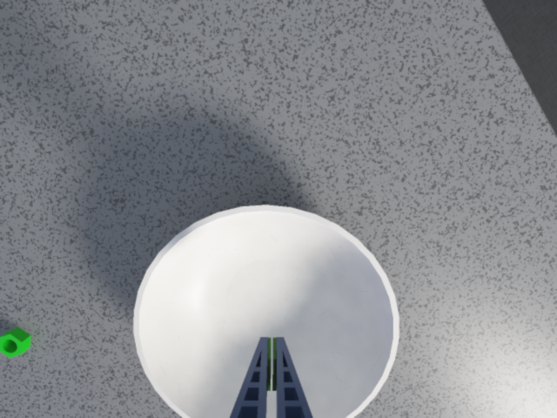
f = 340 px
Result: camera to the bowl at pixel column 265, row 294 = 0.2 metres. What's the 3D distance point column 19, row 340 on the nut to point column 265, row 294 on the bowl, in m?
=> 0.15
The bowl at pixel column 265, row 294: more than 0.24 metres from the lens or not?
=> no
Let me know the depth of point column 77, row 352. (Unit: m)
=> 0.21
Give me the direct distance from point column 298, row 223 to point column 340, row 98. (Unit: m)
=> 0.07
